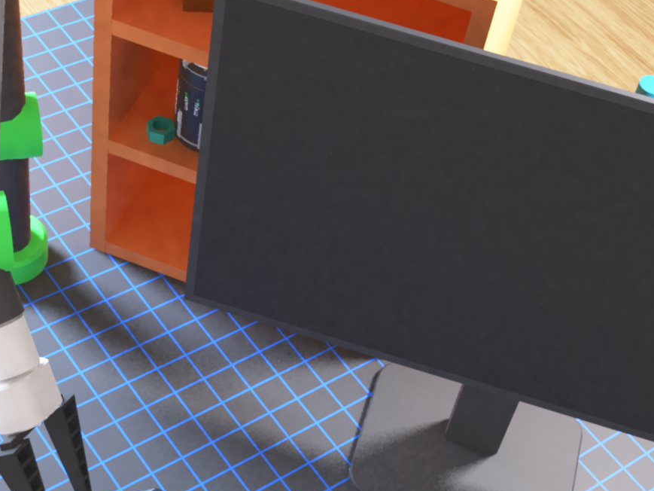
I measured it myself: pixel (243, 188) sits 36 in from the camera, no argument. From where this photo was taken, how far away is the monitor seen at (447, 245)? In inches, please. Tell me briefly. The depth is 35.5 in.
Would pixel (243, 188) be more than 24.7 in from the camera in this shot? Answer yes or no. Yes.
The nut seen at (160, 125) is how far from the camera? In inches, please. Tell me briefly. The depth is 42 in.
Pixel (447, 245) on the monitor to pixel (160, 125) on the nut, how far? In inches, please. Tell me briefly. It comes to 11.3 in.
